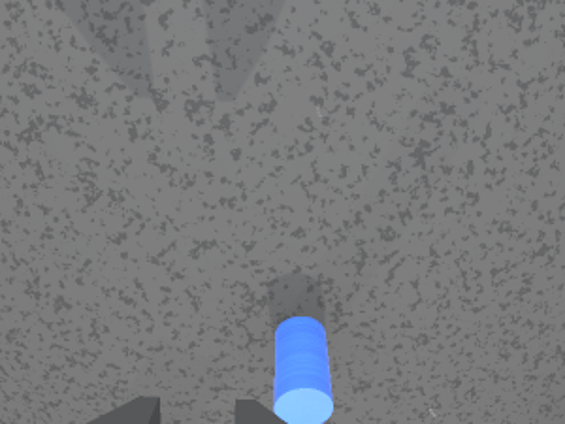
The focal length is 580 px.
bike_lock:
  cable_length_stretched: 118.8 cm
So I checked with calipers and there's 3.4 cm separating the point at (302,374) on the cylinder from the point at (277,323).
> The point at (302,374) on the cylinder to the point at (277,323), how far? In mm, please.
34mm
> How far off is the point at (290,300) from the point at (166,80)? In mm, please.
94mm
